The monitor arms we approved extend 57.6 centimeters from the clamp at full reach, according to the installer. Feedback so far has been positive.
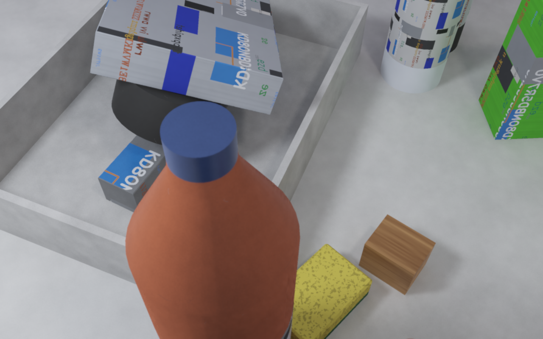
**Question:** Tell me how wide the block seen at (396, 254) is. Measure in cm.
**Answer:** 5.3 centimeters.

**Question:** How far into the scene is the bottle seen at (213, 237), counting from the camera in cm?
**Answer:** 23.3 centimeters.

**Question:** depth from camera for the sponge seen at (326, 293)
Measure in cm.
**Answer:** 47.7 centimeters.

